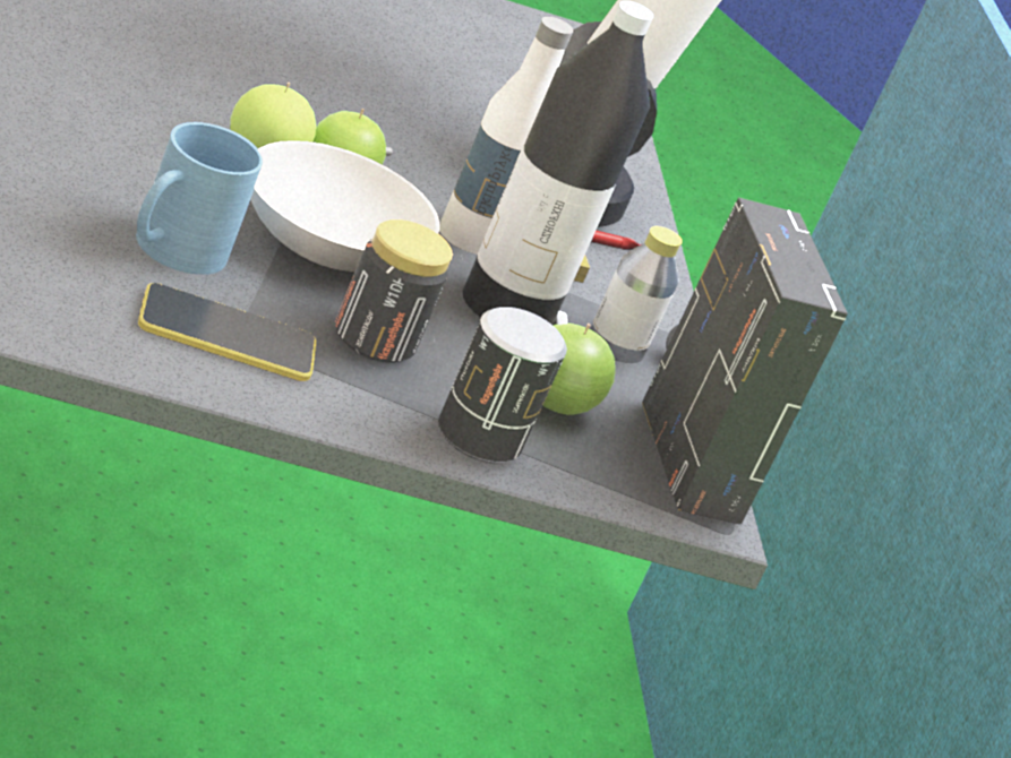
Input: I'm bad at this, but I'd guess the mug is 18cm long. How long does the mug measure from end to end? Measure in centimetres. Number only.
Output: 13
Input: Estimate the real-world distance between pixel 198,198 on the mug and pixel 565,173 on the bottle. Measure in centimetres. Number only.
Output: 32
